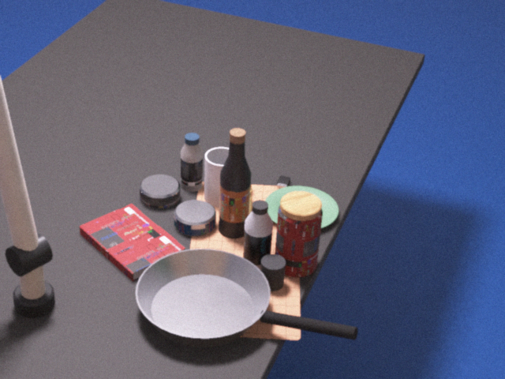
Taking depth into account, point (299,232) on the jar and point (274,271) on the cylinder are 0.08 meters apart.
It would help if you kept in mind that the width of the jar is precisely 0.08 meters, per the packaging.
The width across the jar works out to 0.08 meters.
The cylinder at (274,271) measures 0.04 meters across.
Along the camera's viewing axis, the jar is 1.68 meters out.
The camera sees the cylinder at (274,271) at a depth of 1.69 meters.
